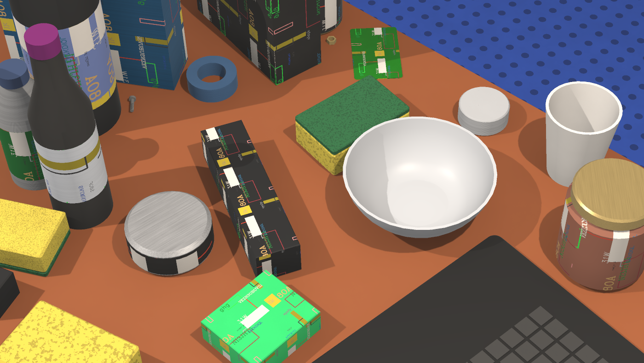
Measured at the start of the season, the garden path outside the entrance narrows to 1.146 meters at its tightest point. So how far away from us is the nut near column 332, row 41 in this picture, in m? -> 1.407 meters
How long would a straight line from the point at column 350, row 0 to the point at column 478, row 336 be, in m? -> 1.444 meters
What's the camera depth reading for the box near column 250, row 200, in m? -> 1.201 meters
